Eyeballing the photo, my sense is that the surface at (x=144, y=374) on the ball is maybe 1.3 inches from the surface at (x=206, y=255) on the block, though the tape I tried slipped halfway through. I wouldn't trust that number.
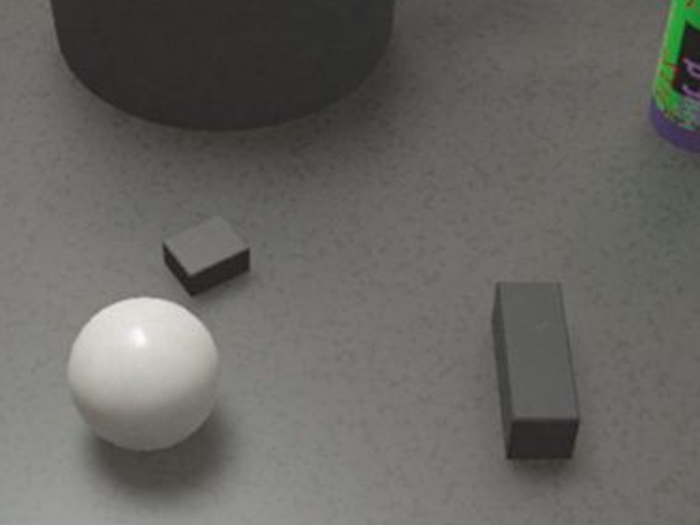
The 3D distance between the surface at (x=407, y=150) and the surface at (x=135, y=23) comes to 6.2 inches.
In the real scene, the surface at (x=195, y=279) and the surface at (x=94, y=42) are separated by 6 inches, point to point.
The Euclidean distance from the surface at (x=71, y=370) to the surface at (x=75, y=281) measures 4 inches.
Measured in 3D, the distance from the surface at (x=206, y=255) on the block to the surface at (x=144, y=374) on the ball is 4.5 inches.
